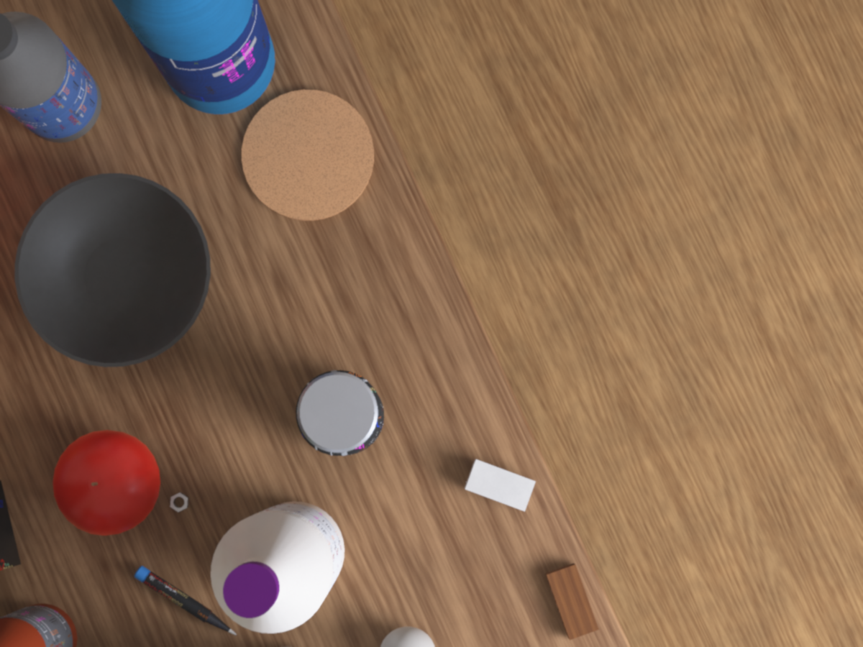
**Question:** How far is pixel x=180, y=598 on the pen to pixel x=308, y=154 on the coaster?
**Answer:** 35.4 centimeters

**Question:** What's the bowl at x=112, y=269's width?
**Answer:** 14.5 centimeters

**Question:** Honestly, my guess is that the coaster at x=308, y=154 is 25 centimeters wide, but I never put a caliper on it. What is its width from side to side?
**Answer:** 10.3 centimeters

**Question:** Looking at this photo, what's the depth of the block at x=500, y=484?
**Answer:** 107.8 centimeters

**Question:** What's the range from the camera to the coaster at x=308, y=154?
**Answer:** 111.4 centimeters

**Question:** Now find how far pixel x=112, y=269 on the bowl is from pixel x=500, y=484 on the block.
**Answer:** 34.2 centimeters

